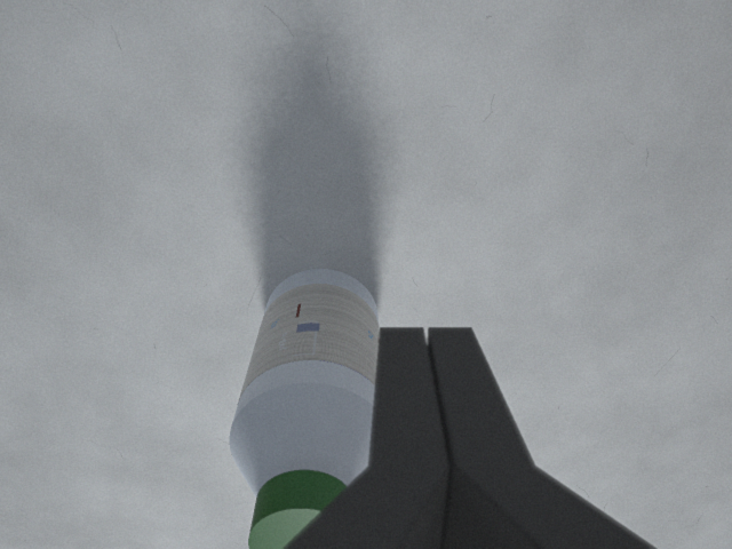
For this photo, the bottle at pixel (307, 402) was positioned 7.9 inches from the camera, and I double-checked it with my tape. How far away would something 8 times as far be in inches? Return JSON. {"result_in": 63.2}
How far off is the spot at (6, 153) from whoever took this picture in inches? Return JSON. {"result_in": 10.3}
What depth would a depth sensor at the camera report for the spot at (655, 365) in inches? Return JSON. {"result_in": 13.4}
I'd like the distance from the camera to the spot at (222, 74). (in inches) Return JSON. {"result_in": 9.8}
